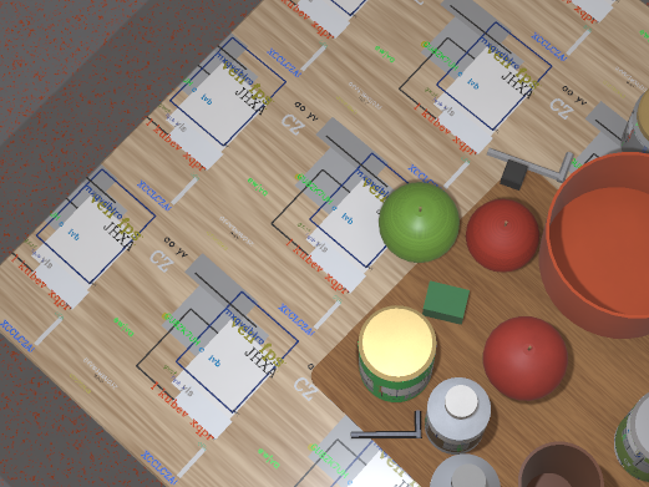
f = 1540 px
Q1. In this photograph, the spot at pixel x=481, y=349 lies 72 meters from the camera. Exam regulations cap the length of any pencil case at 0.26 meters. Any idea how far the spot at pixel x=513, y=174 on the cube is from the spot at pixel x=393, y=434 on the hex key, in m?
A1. 0.3 meters

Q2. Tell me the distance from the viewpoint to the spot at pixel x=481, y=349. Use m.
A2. 72 meters can't be right. It looks like about 1.56 meters.

